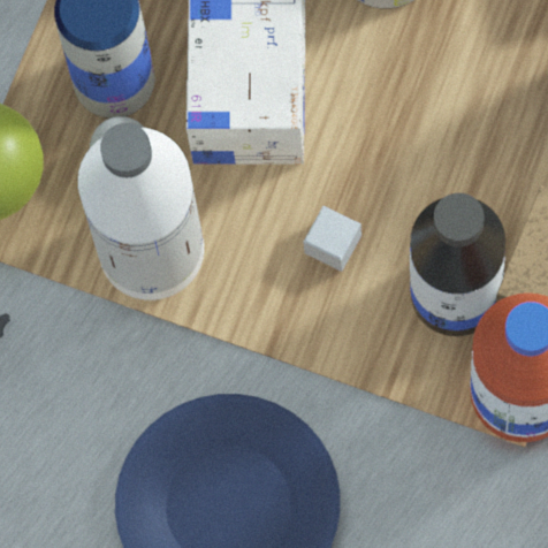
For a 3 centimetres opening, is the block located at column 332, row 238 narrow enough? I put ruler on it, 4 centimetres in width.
no
